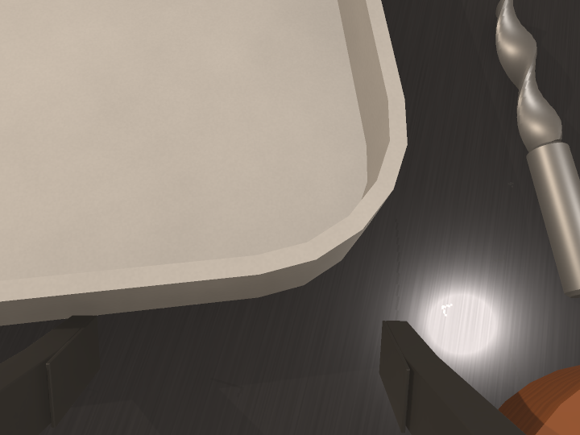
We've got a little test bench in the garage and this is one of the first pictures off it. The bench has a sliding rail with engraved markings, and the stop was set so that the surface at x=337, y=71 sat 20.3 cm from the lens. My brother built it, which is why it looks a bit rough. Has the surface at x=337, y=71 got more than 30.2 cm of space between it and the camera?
no
